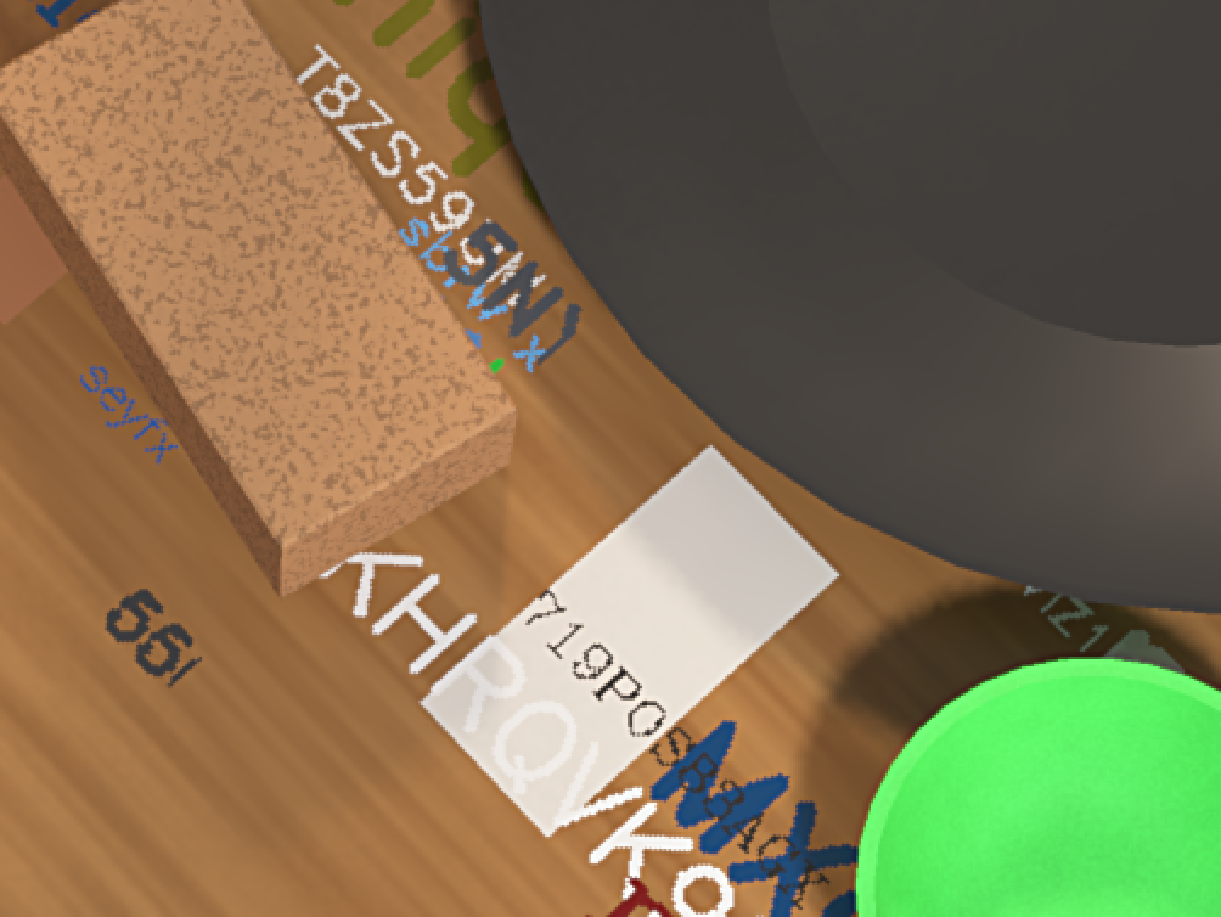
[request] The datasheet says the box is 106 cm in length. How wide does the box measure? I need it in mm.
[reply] 53 millimeters
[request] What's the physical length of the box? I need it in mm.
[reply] I think there's been a mix-up: it looks like 106 millimeters, not 106 cm.
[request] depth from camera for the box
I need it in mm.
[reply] 887 millimeters
